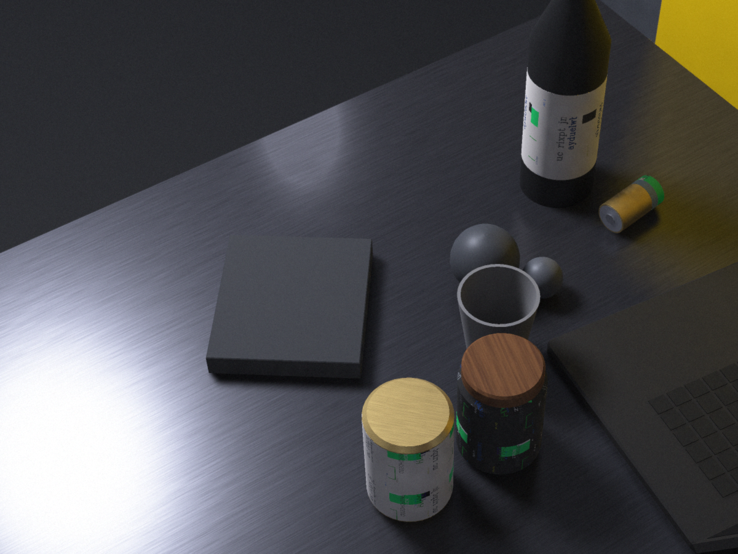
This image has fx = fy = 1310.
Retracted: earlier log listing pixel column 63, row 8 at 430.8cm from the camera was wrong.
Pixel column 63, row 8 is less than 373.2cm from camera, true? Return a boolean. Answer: True
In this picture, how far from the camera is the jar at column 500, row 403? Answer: The z-distance from the camera to the jar at column 500, row 403 is 105.5cm.
